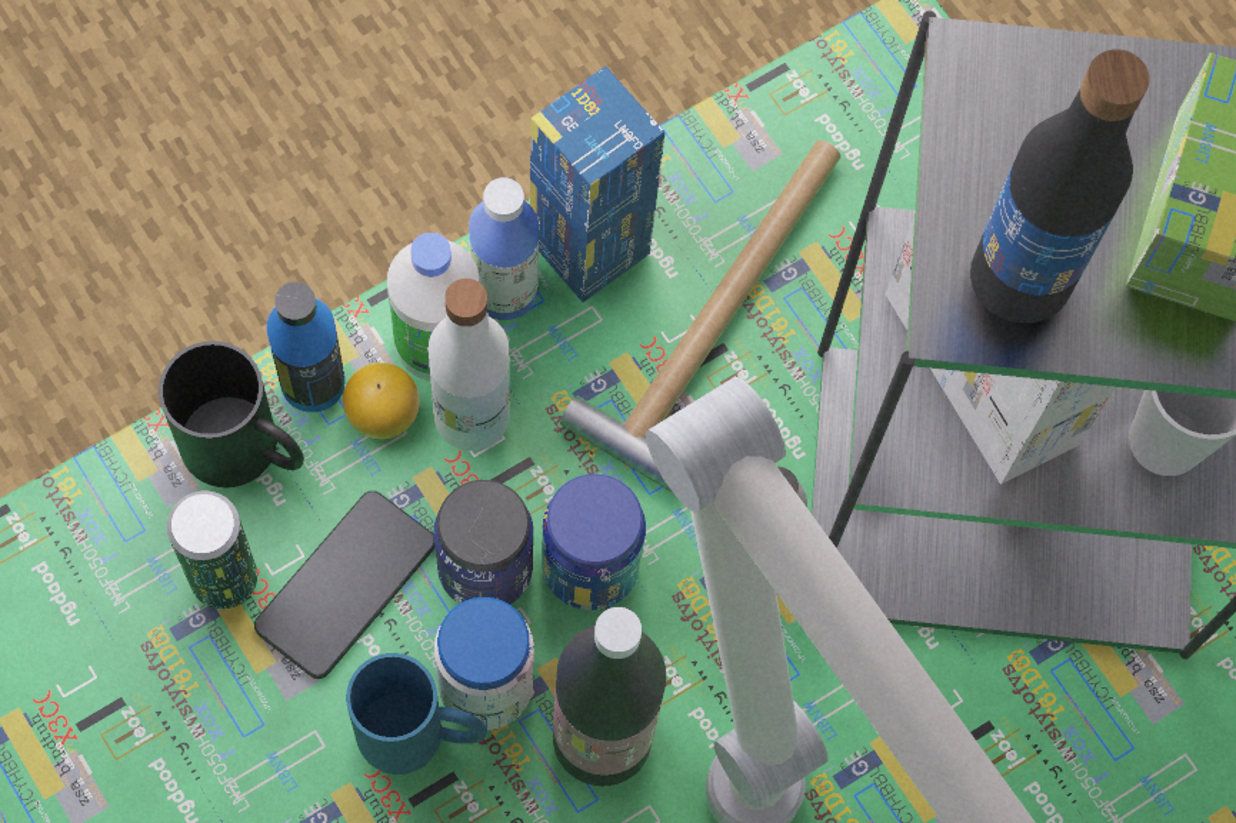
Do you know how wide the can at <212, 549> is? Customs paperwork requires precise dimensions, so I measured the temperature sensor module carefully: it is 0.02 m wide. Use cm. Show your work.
Depth ≈ 172.6 cm
Edge pixels: (181, 563), (245, 536)
Size in pixels = √((245 - 181)² + (563 - 536)²) = 69 px
Focal length ≈ 2380 px
Actual size = depth × size in pixels / focal length = 172.6 × 69 / 2380 = 5.0 cm
